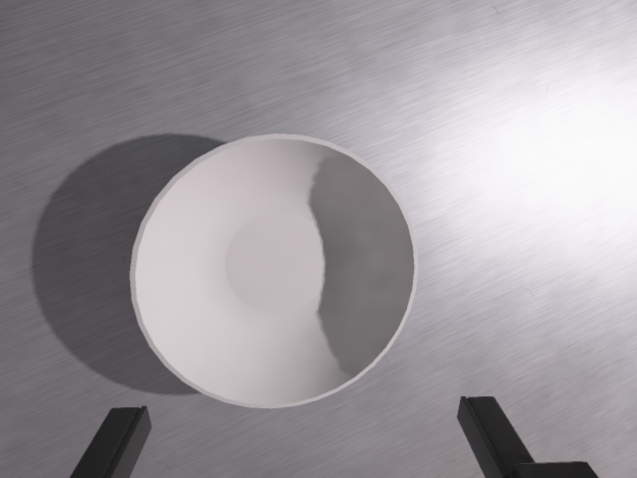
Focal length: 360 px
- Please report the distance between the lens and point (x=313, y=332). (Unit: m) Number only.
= 0.286
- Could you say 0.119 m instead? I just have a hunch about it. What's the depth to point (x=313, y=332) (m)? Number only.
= 0.286
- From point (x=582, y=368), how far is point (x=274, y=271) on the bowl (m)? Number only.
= 0.339
